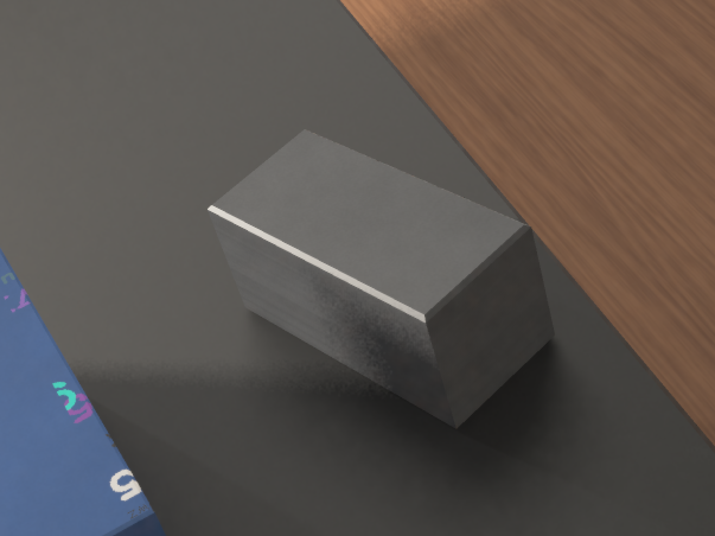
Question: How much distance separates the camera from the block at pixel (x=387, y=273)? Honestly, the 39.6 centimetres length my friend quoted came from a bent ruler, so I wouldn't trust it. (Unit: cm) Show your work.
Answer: Actual span: about 9.8 cm
Endpoints: (240, 182), (535, 351)
Span in pixels = sqrt((535 - 240)^2 + (351 - 182)^2) = 340 px
Focal length: about 1560 px
Depth = focal length * actual span / span in pixels = 1560 * 9.8 / 340 = 45.0 cm
